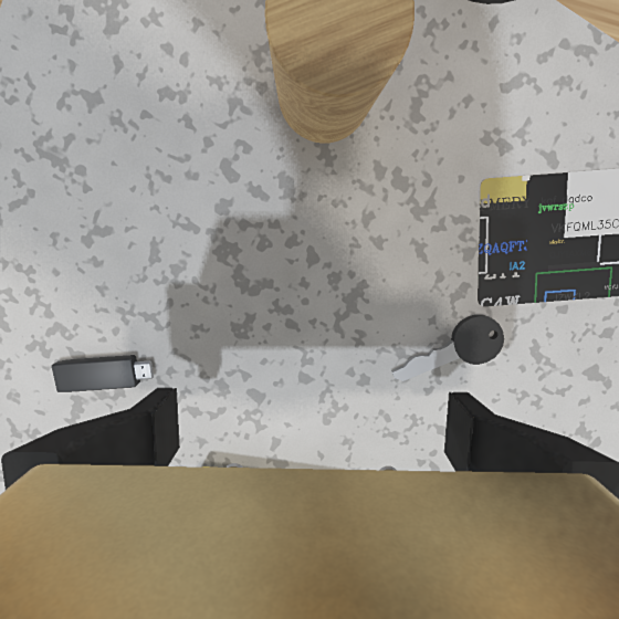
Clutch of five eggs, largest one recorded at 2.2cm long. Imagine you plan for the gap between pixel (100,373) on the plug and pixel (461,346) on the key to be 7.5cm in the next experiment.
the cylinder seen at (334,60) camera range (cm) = 9.9
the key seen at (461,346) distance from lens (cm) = 17.7
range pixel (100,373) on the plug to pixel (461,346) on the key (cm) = 15.8
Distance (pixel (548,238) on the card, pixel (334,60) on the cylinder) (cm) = 12.4
